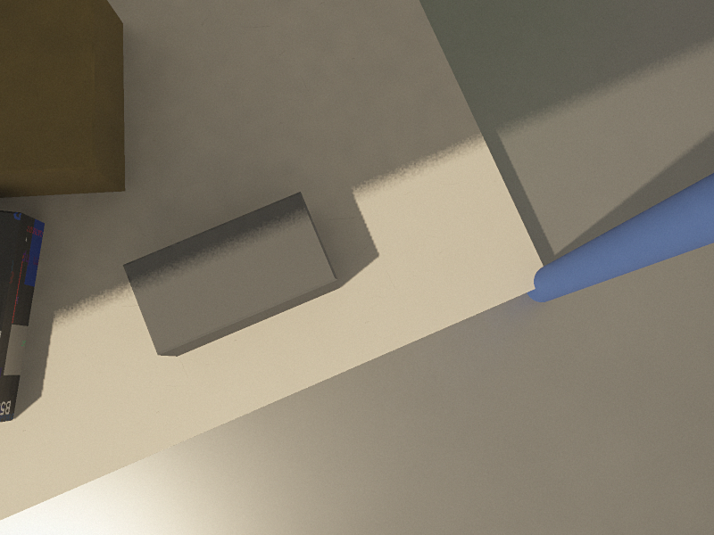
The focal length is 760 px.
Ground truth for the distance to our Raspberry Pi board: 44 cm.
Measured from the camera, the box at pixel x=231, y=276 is 26.2 cm away.
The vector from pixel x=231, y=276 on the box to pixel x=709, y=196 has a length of 16.2 cm.
